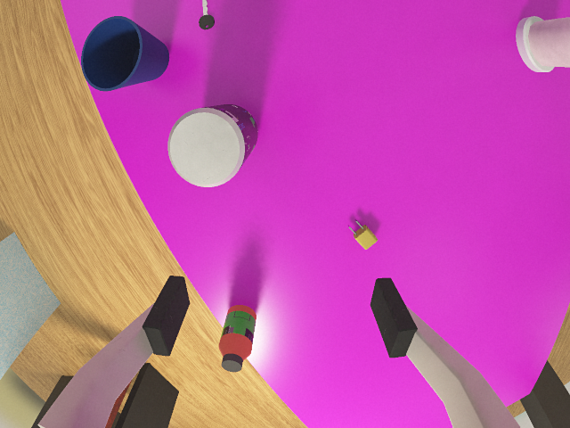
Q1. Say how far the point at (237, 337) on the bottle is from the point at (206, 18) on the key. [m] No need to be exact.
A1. 0.43 m

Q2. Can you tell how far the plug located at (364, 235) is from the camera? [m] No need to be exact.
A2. 0.38 m

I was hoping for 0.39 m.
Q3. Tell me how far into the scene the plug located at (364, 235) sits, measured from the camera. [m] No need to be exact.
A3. 0.38 m

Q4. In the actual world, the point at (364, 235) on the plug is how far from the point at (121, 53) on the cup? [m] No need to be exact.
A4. 0.4 m

